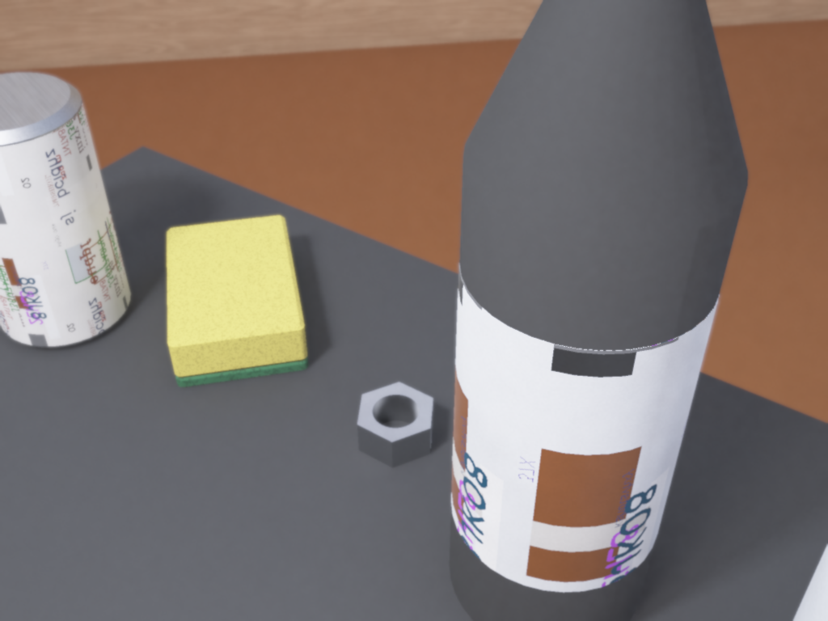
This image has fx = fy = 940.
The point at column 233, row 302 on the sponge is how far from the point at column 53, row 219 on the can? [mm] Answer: I get 90 millimeters.
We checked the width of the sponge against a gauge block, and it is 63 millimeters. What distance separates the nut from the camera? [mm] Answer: The camera is 430 millimeters from the nut.
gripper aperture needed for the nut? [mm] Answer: 32 millimeters wide.
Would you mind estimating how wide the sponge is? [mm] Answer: The stated value is 63 millimeters.
